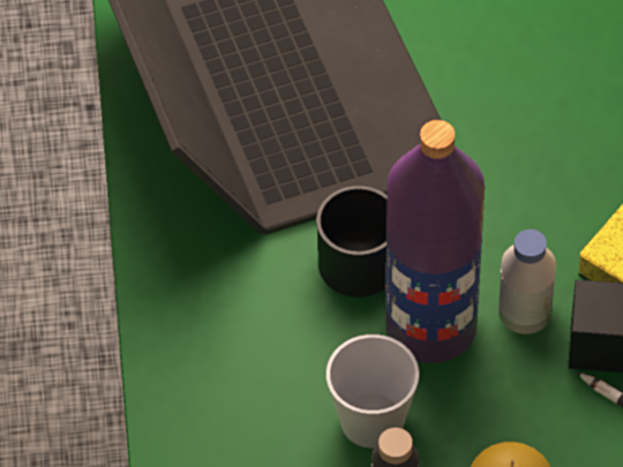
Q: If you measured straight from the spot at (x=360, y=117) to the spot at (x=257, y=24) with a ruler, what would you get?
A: 0.16 m
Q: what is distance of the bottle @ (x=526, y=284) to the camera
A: 2.84 m
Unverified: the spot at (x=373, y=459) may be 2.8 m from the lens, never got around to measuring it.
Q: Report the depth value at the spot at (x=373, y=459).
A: 2.76 m
